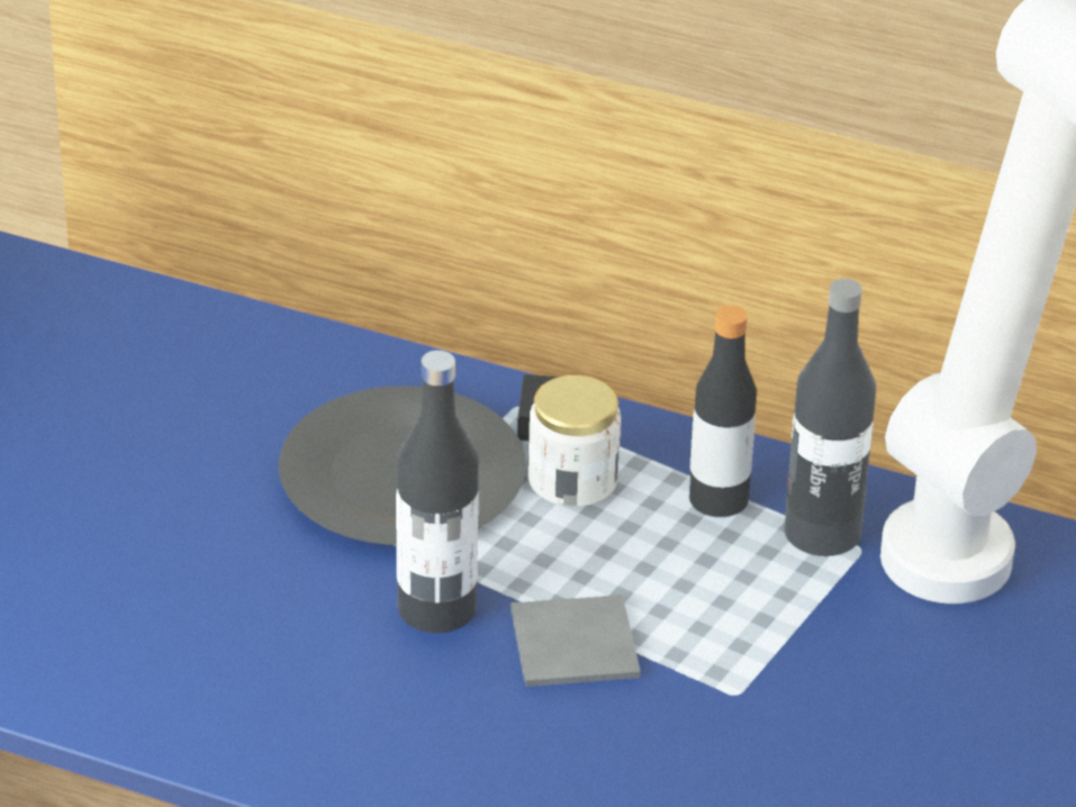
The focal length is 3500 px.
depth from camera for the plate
3.52 meters.

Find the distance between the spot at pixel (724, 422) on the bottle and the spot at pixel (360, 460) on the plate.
0.38 meters.

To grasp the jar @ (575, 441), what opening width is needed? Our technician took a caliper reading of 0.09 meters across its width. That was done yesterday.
0.09 meters.

